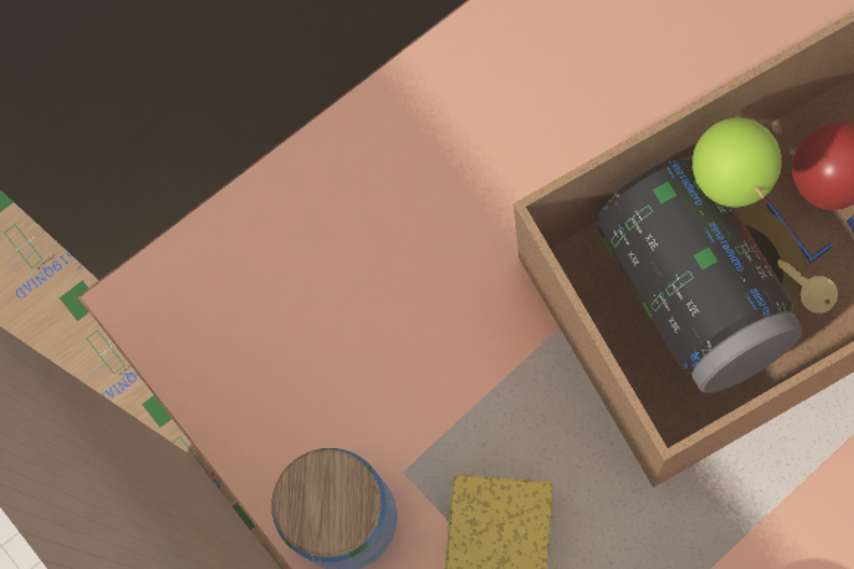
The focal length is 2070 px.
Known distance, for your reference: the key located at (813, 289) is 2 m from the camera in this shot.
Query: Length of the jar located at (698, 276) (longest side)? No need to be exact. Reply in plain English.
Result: 0.2 m.
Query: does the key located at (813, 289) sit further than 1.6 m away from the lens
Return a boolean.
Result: True
